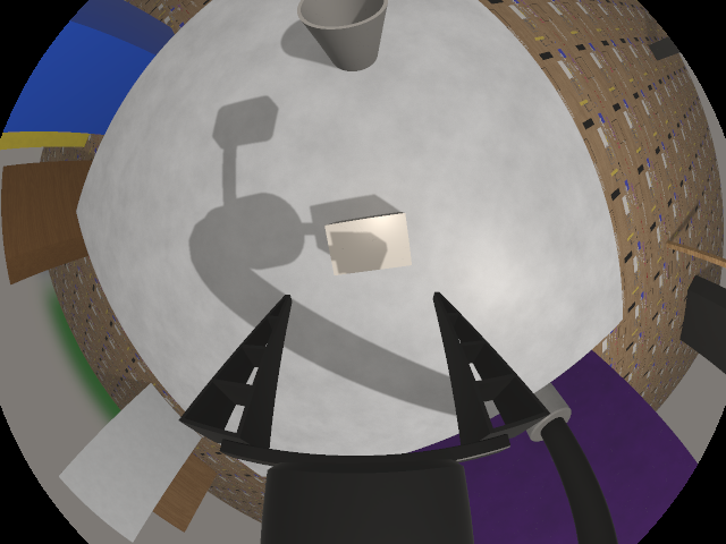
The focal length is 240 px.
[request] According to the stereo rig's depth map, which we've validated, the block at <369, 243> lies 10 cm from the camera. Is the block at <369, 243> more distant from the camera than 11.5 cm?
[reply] Nope
